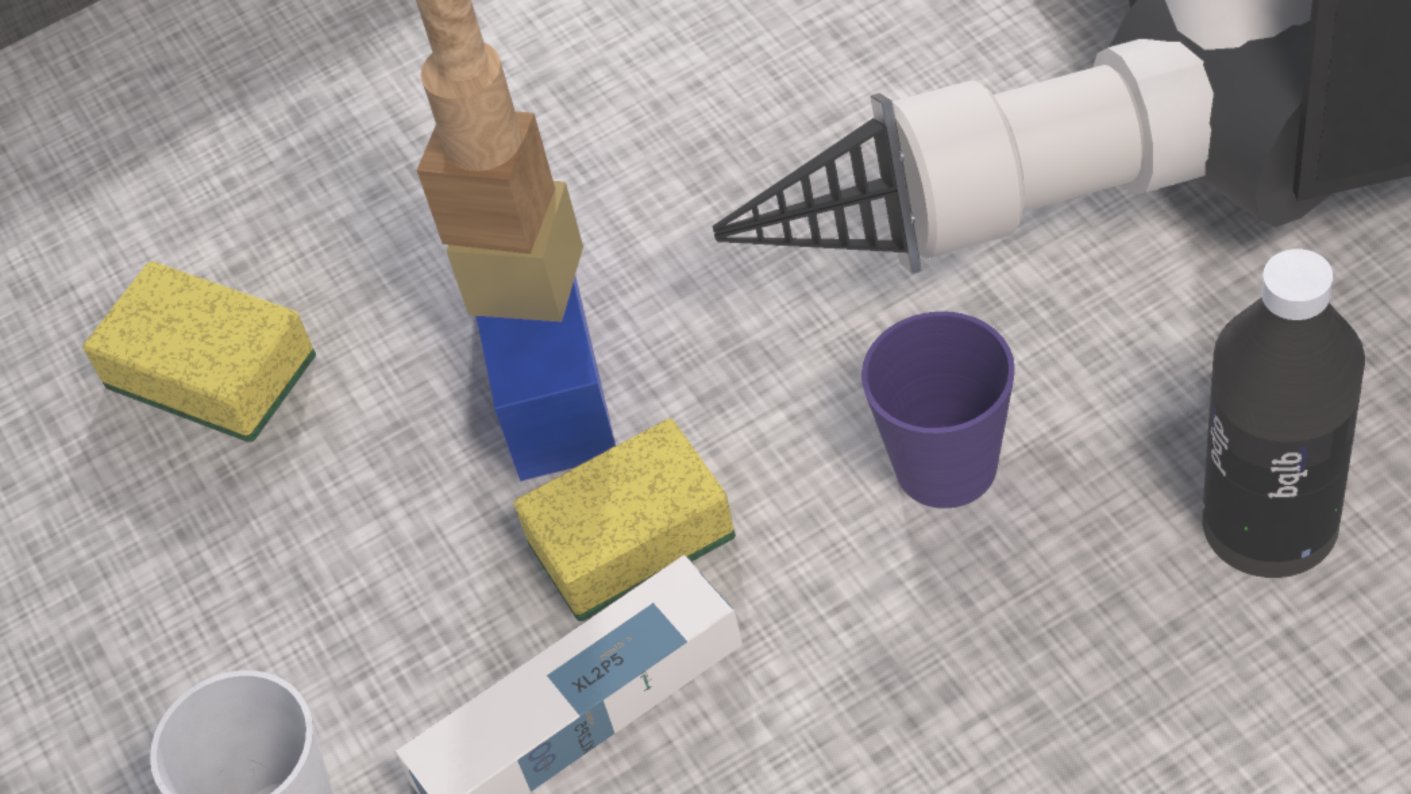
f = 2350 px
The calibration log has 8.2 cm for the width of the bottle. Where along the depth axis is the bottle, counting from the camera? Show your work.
True size ≈ 8.2 cm (from the question)
Edge pixels: (1210, 402), (1354, 424)
Size in the image = √((1354 - 1210)² + (424 - 402)²) = 146 px
Distance = focal length · true size / size in the image = 2350 · 8.2 / 146 = 132.0 cm
